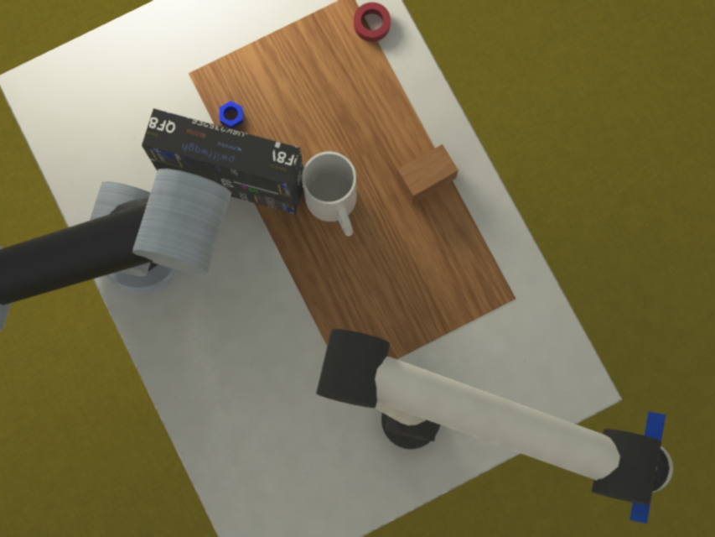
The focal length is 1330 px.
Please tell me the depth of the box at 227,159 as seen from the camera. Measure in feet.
The camera is 5.6 ft from the box at 227,159.
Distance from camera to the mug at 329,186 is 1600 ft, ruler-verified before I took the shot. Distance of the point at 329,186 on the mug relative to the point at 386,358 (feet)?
It's about 1.9 ft.
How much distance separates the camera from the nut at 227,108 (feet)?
Close to 6.2 ft.
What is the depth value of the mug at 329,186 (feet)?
That 1600 ft doesn't fit this picture. I'd estimate 6.1 ft.
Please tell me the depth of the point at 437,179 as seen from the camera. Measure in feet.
It's about 6 ft away.
